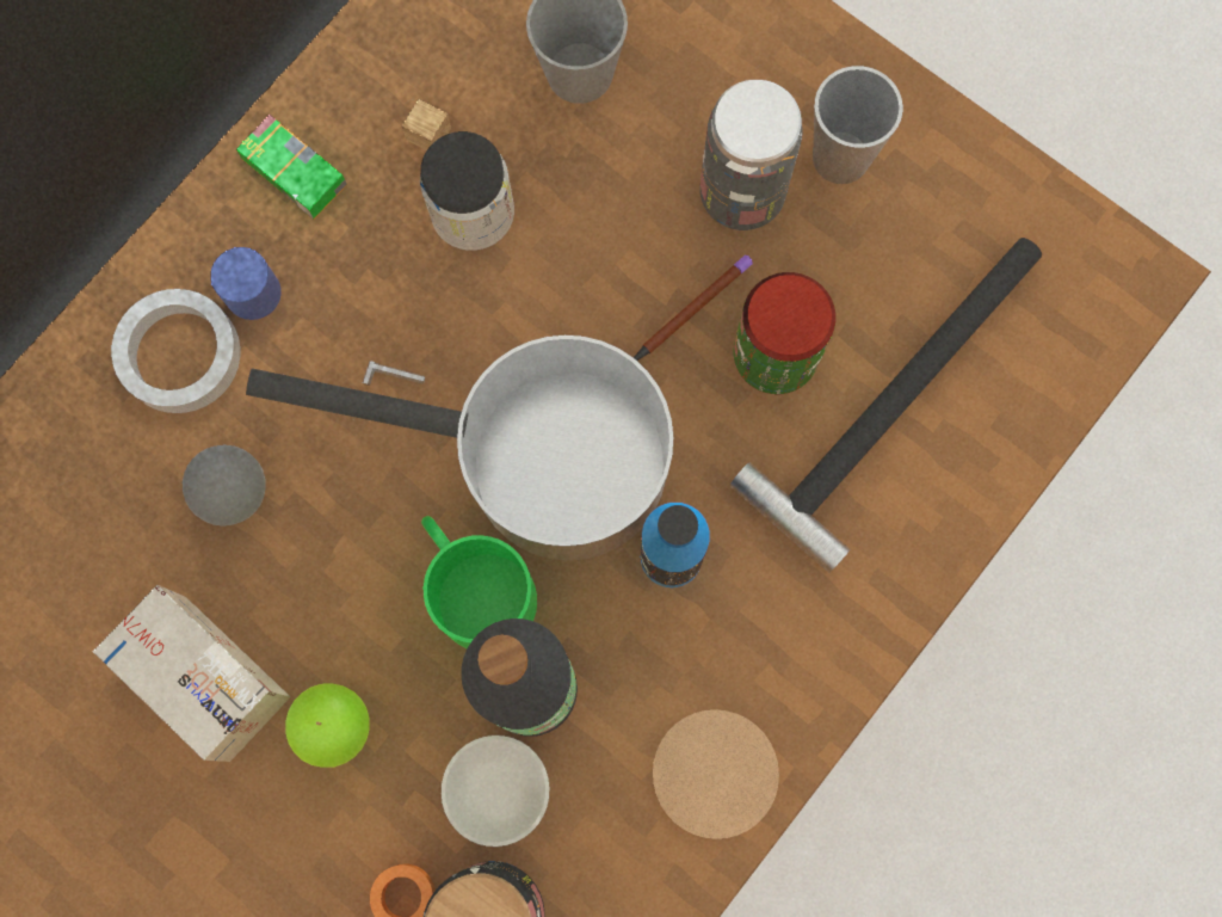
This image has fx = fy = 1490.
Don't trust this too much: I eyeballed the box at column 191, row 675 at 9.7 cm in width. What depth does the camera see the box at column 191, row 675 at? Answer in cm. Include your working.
Real span ≈ 7.8 cm
Opposite edges: (156, 712), (227, 637)
Apparent span = sqrt((227 - 156)^2 + (712 - 637)^2) = 103 px
Depth = focal length * real span / apparent span = 1490 * 7.8 / 103 = 112.8 cm
